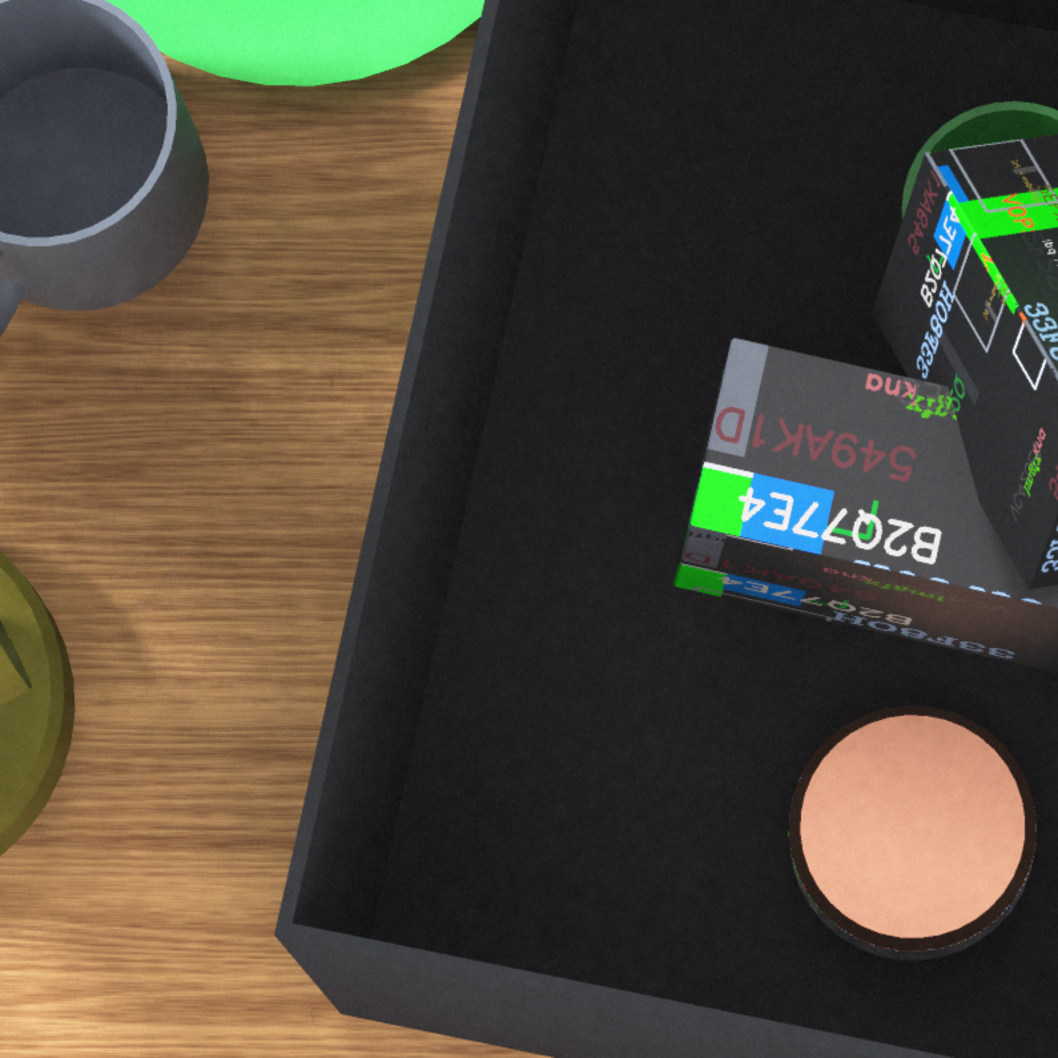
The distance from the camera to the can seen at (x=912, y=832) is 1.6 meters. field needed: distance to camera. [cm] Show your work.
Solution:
Depth ≈ 160.0 cm (your figure)
There's nothing to calculate: the depth is 160.0 cm.
